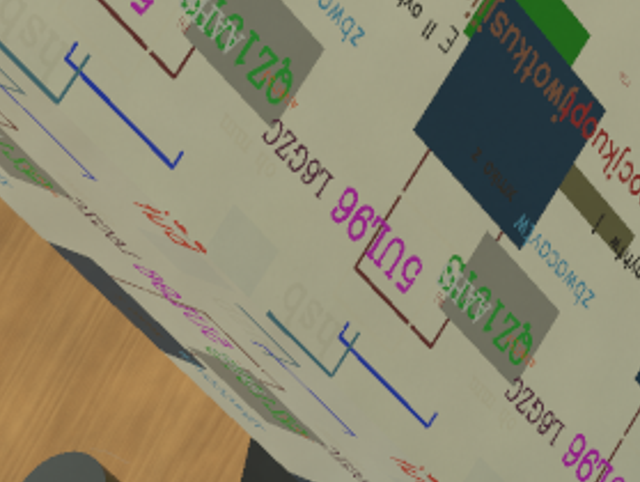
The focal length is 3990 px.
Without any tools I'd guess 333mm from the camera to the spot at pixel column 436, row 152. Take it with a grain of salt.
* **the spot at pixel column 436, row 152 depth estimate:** 611mm.
